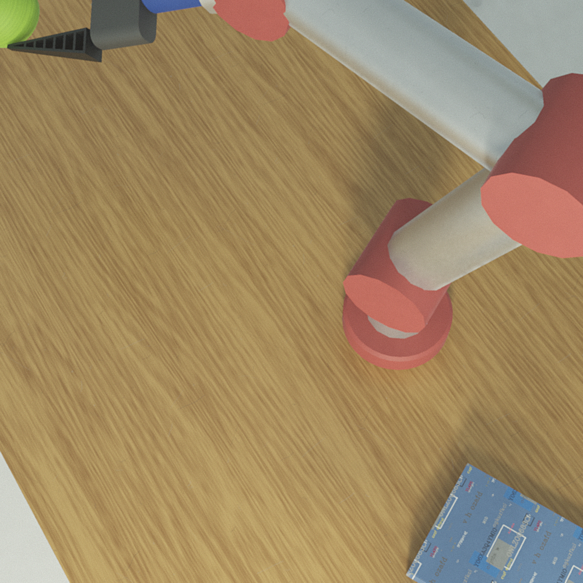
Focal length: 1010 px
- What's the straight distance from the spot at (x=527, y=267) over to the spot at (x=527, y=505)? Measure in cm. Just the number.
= 30
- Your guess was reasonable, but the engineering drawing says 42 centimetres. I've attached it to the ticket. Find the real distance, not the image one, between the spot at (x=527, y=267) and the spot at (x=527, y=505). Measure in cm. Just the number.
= 42
